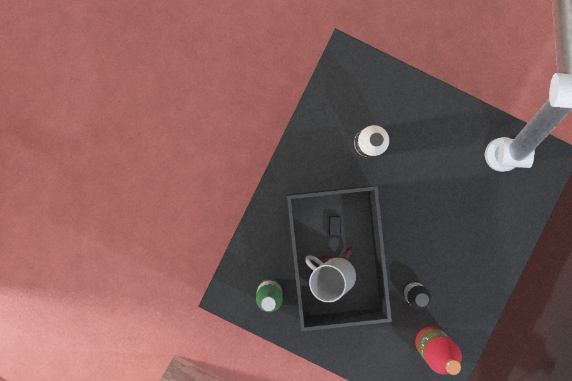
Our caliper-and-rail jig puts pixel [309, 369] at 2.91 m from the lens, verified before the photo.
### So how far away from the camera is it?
2.91 m

